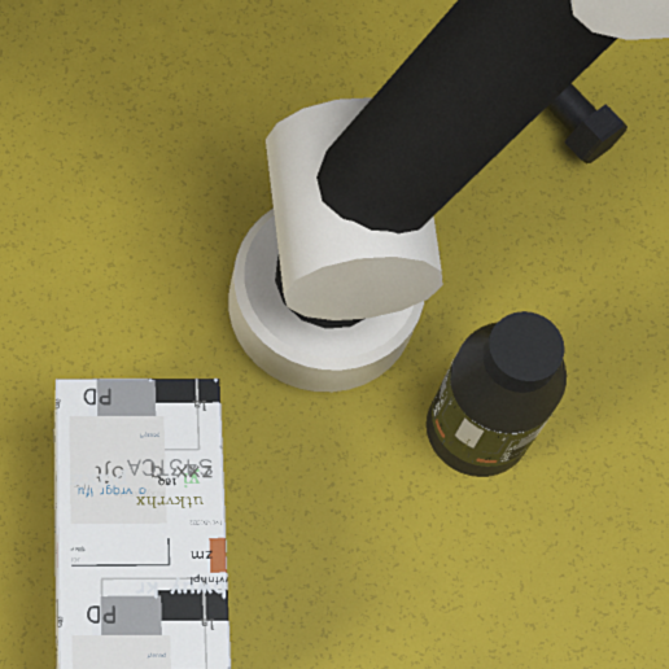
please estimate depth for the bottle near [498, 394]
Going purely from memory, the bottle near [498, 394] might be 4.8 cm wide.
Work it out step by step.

Physical size ≈ 4.4 cm
Edge pixels: (450, 368), (547, 418)
Apparent size = √((547 - 450)² + (418 - 368)²) = 109 px
Focal length ≈ 2120 px
Distance from the camera = focal length · physical size / apparent size = 2120 · 4.4 / 109 = 85.6 cm
